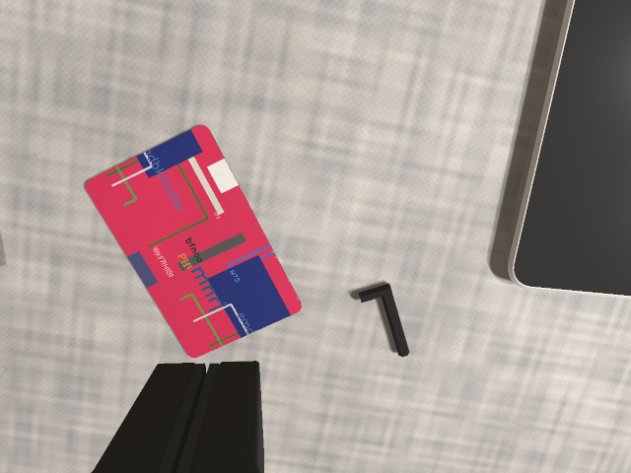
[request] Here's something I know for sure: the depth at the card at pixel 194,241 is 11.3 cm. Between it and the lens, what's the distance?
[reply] 11.3 cm
